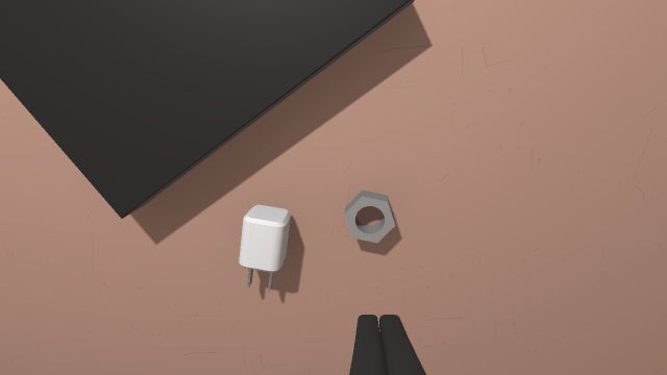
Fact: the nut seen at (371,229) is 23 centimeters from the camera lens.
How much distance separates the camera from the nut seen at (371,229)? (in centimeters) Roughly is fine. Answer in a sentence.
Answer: The answer is 23 centimeters.
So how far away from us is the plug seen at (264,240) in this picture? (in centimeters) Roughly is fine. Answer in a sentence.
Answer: That's 22 centimeters.
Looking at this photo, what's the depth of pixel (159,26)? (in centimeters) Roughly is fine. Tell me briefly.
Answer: Depth: 19 centimeters.
